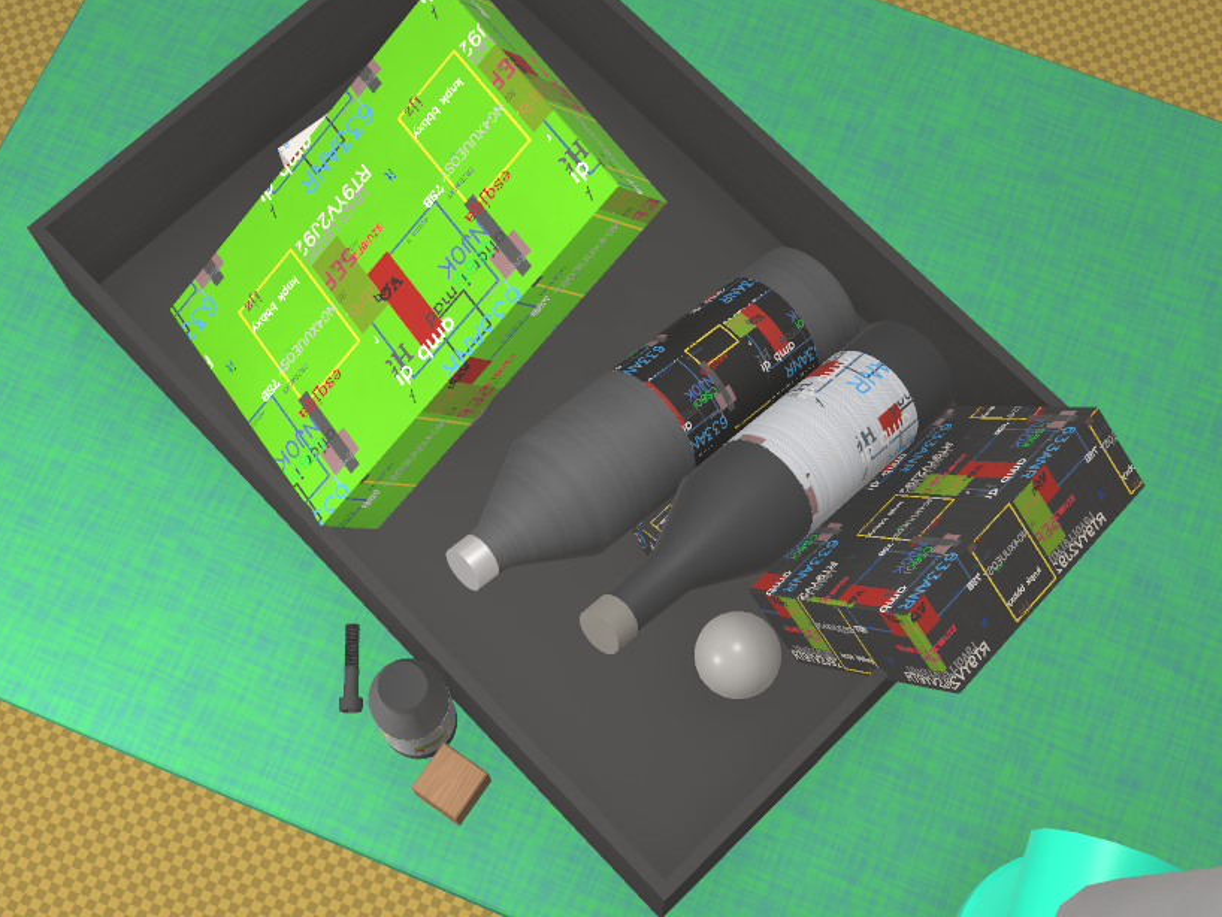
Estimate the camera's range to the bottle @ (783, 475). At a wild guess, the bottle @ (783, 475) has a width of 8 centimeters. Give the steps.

Physical span ≈ 7.4 cm
Endpoints: (723, 446), (801, 541)
Span in the image = sqrt((801 - 723)^2 + (541 - 446)^2) = 123 px
Focal length ≈ 2070 px
Distance from the camera = focal length * physical span / span in the image = 2070 * 7.4 / 123 = 124.5 cm
